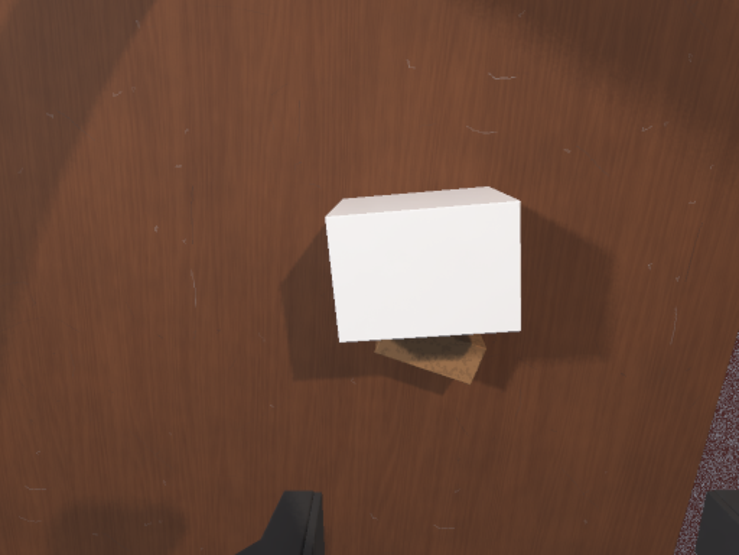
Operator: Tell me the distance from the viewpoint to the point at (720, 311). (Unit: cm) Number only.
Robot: 35.2
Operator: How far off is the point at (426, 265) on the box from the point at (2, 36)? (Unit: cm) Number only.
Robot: 32.9
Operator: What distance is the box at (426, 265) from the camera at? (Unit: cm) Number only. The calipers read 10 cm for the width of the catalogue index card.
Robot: 26.1
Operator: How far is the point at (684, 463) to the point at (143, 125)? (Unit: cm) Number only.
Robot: 48.7
